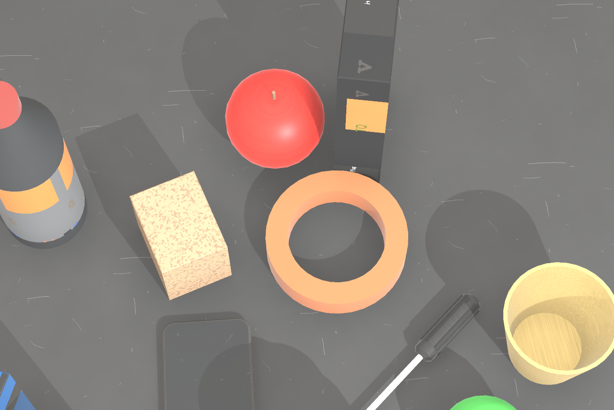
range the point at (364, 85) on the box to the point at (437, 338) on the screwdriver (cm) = 21.5
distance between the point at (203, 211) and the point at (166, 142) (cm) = 11.4
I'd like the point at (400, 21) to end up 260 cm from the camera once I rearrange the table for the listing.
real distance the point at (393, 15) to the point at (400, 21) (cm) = 20.7
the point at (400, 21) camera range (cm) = 121
